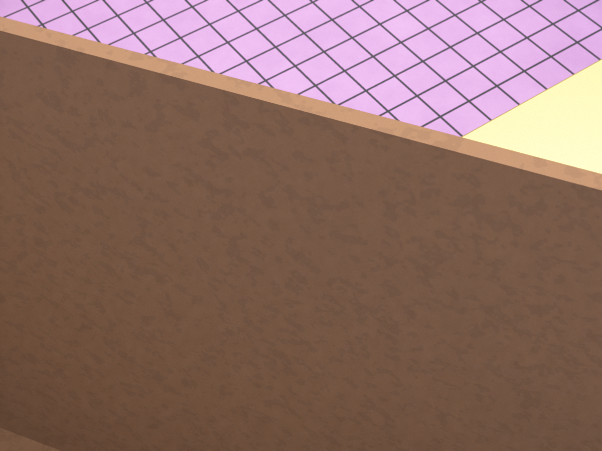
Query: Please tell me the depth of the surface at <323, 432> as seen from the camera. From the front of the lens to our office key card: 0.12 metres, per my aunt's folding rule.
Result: Its depth is about 0.316 metres.
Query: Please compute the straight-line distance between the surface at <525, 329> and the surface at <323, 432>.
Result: Roughly 0.094 metres.
